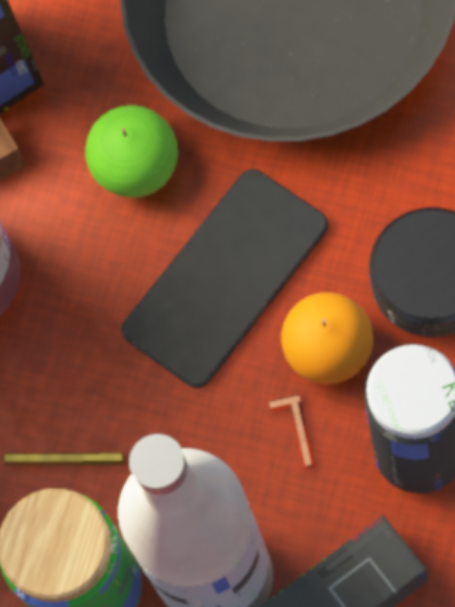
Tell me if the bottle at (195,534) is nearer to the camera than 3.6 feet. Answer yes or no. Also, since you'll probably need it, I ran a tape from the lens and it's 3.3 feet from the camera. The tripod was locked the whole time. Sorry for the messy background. yes
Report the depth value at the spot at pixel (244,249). 4 feet
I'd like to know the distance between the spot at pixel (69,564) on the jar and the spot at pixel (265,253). 0.7 feet
